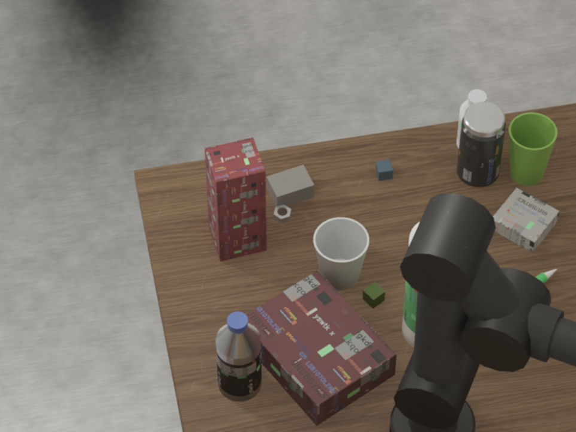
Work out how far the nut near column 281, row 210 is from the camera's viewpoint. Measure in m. Roughly 3.18 m.
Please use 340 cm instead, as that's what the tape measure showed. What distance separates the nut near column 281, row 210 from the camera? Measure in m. Depth: 3.4 m.
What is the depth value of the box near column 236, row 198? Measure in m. It's 3.22 m away.
